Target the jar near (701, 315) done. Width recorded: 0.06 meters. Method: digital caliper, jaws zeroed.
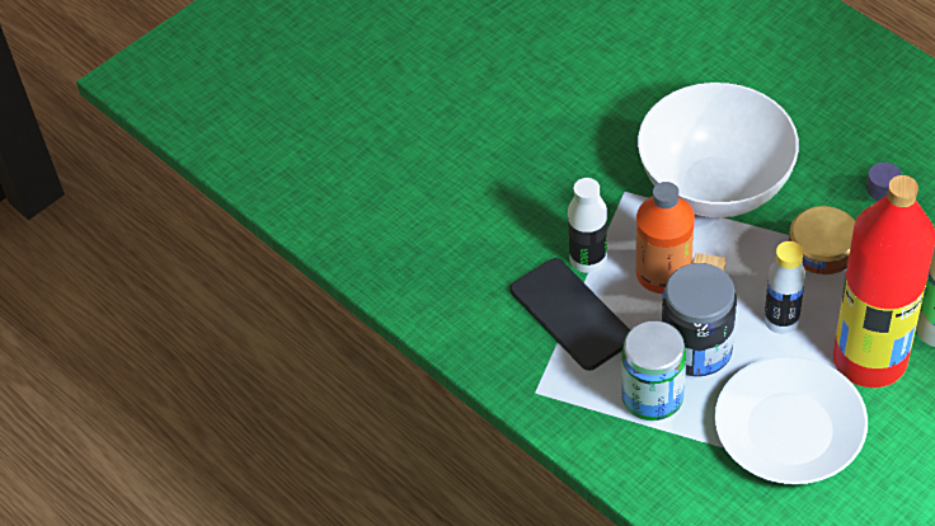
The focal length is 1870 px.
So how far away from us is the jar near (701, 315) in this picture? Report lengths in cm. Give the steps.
Actual span ~ 6.0 cm, as given
Endpoints: (662, 319), (734, 319)
Apparent span = 734 - 662 = 72 px
Distance from the camera = focal length * actual span / apparent span = 1870 * 6.0 / 72 = 155.8 cm
